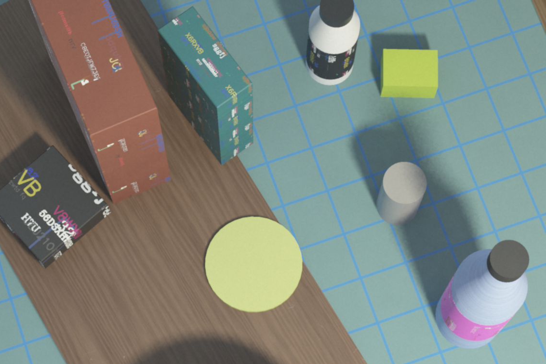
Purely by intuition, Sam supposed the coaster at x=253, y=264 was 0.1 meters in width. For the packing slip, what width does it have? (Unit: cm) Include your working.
Distance ≈ 137.9 cm
Endpoints: (205, 264), (301, 264)
Apparent size = 301 - 205 = 96 px
Focal length ≈ 1500 px
Actual size = distance * apparent size / focal length = 137.9 * 96 / 1500 = 8.8 cm
